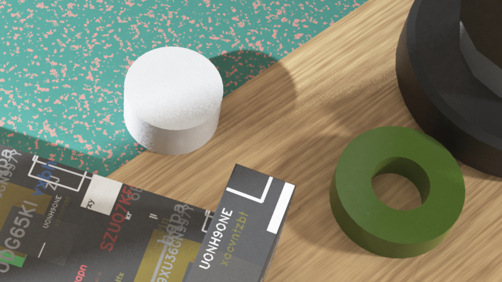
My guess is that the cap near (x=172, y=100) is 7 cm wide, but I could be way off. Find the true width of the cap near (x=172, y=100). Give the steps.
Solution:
Depth ≈ 57.0 cm
Edge pixels: (124, 100), (221, 100)
Span in the image = 221 - 124 = 97 px
Focal length ≈ 1090 px
Real span = depth × span in the image / focal length = 57.0 × 97 / 1090 = 5.1 cm
